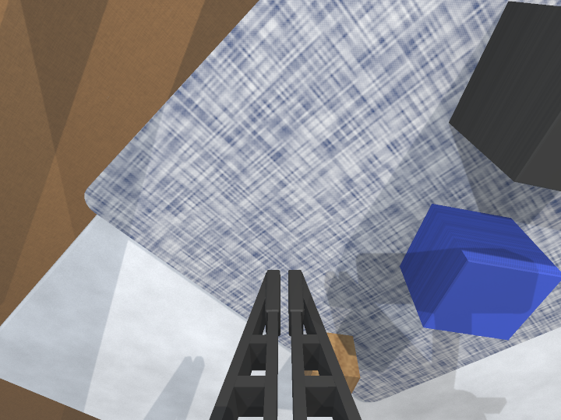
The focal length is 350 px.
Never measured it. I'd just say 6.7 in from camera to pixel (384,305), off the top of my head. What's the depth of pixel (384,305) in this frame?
I'd estimate 9.1 in.
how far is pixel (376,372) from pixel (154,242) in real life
It comes to 7.7 in.
